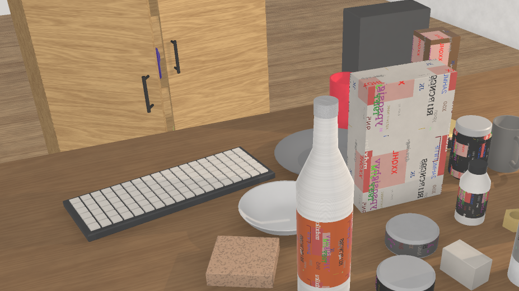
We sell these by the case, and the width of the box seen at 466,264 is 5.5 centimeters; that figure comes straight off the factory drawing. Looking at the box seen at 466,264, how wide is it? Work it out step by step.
Real span = 5.5 cm (as stated)
No estimate is needed, so the answer is 5.5 cm.
